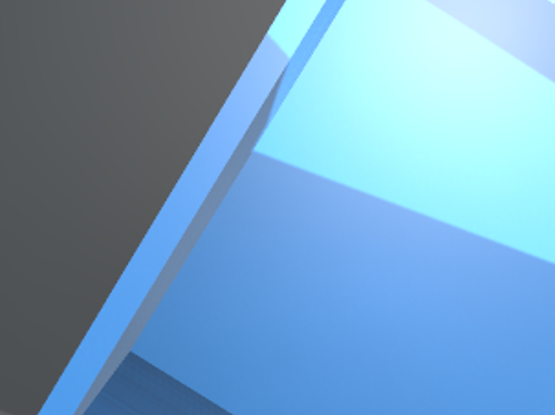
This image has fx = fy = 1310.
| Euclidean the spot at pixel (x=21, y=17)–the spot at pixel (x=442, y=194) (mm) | 85 |
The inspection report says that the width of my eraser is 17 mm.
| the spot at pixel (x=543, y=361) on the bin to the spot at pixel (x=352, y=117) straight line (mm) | 58 |
